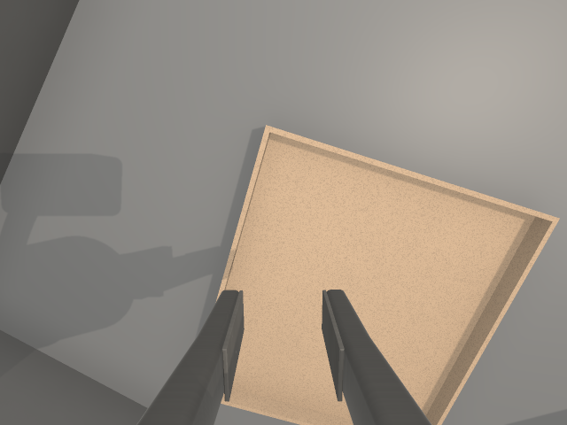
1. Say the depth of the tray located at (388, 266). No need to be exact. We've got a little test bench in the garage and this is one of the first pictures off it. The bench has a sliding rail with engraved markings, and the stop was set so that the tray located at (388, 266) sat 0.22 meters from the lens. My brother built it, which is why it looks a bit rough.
It's 0.22 meters away.
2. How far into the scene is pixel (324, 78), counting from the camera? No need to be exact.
The camera is 0.19 meters from pixel (324, 78).
